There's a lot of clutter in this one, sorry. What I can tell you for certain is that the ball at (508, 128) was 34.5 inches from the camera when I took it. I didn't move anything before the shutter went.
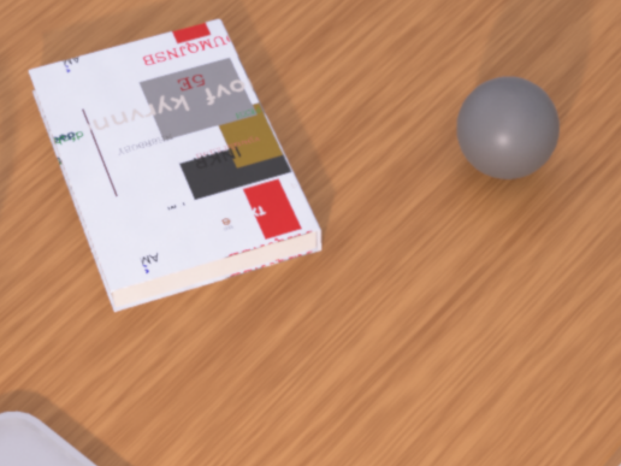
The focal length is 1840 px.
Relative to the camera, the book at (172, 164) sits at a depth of 35.5 inches.
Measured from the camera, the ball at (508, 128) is 34.5 inches away.
